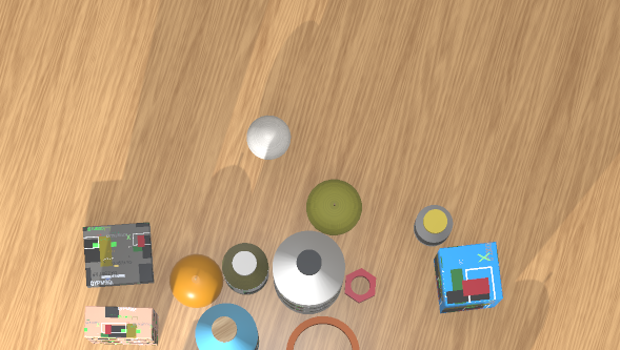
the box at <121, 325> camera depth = 391 cm
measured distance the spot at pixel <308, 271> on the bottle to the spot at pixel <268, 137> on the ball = 32 cm
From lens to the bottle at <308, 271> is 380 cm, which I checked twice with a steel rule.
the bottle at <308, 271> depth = 380 cm
